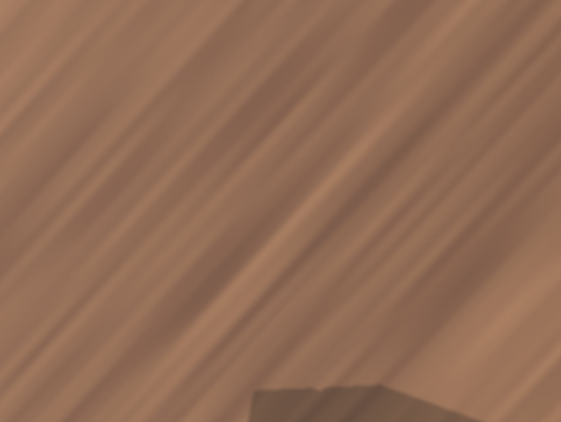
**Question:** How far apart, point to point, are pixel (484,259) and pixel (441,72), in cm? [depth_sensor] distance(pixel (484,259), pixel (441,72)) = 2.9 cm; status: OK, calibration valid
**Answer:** 2.9

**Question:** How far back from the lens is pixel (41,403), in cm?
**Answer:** 14

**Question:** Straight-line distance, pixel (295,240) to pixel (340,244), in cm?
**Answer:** 0.7

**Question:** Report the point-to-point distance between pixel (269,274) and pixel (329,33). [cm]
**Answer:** 3.8

